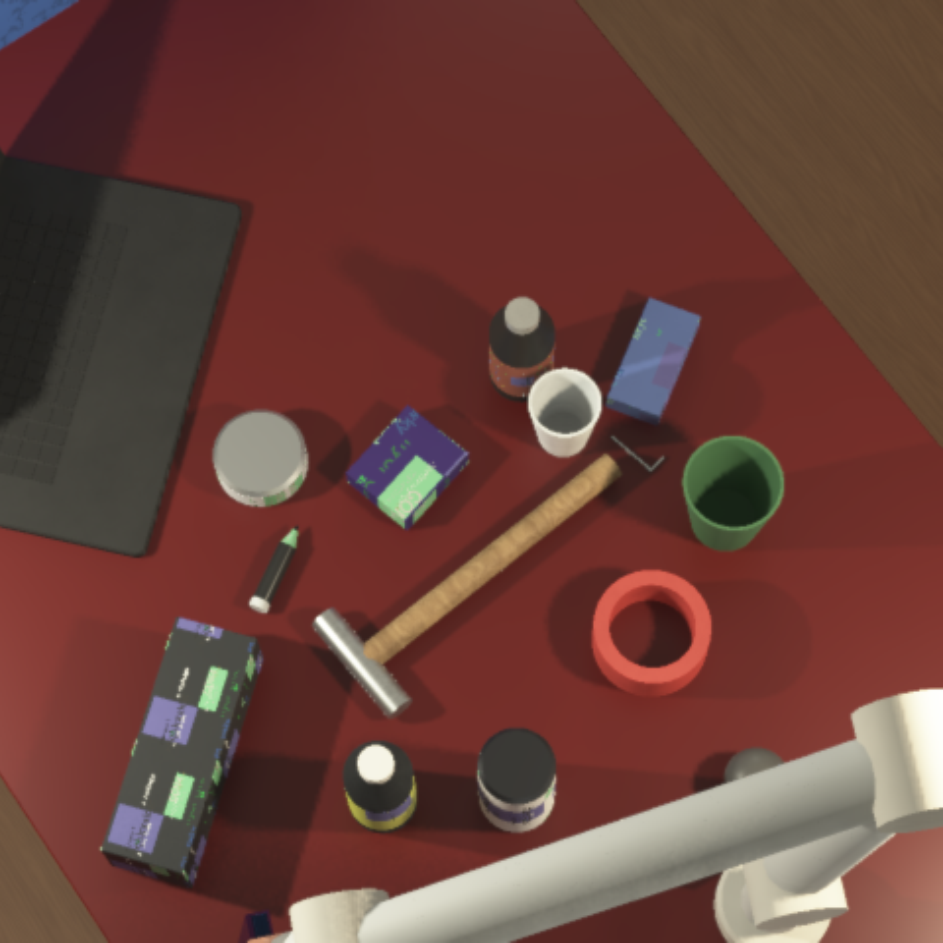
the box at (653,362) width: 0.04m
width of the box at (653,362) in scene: 0.04m.
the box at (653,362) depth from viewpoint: 2.01m.
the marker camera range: 1.98m.
